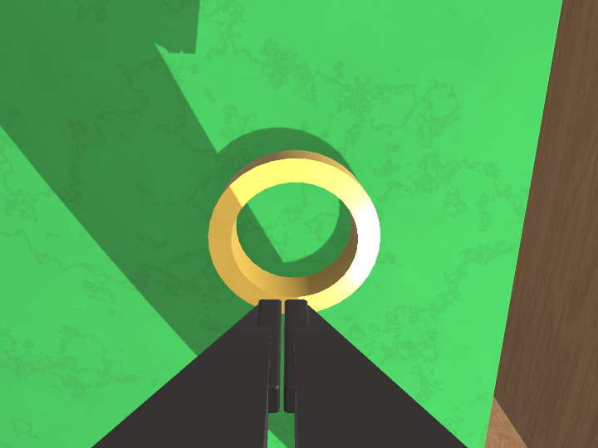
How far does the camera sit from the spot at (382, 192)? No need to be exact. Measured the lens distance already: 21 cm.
21 cm

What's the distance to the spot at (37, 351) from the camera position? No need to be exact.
about 25 cm

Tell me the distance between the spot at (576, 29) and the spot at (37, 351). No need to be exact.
about 80 cm

